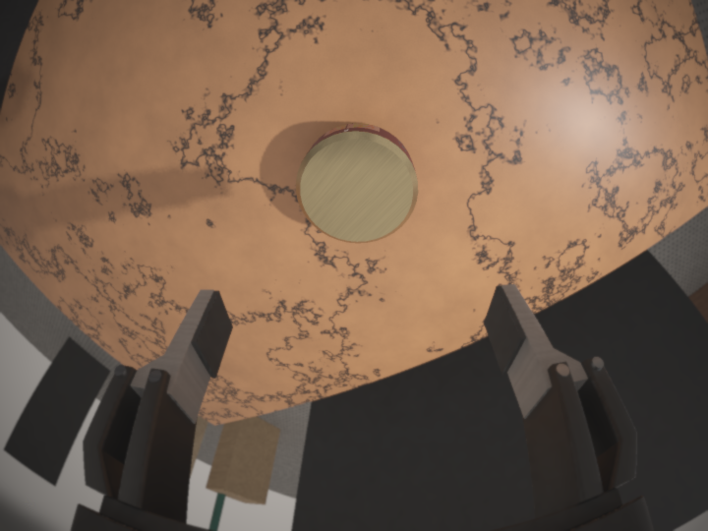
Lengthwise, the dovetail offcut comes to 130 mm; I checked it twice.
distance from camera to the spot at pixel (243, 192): 252 mm
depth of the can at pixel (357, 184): 206 mm
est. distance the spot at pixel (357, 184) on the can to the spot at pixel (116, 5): 263 mm
